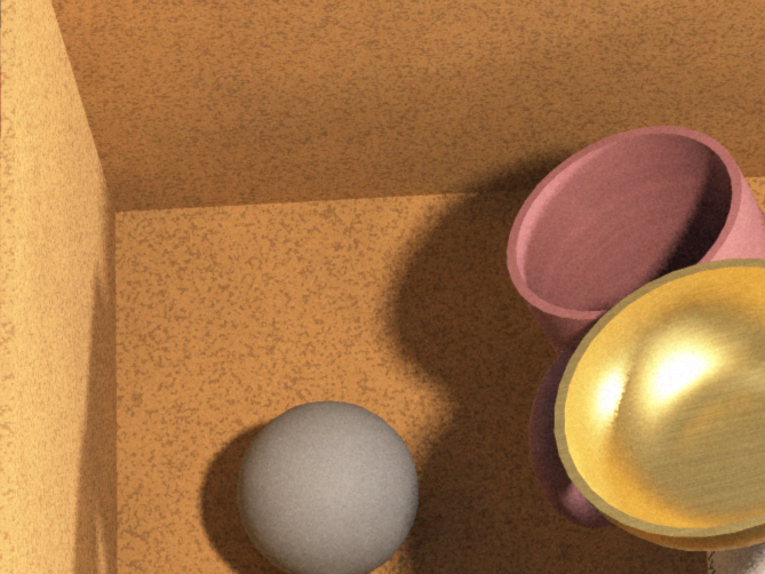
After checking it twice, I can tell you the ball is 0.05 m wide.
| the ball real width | 0.05 m |
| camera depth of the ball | 1.2 m |
